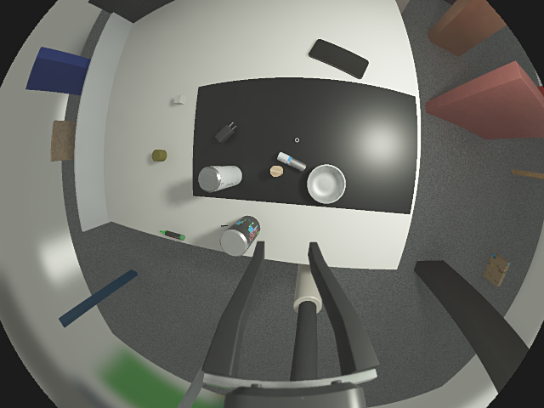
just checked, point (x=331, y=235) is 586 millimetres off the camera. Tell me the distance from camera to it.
586 millimetres
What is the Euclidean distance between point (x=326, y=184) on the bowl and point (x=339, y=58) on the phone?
438 millimetres
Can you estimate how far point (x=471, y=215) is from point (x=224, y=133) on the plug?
2432 millimetres
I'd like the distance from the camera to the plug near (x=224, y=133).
547 millimetres
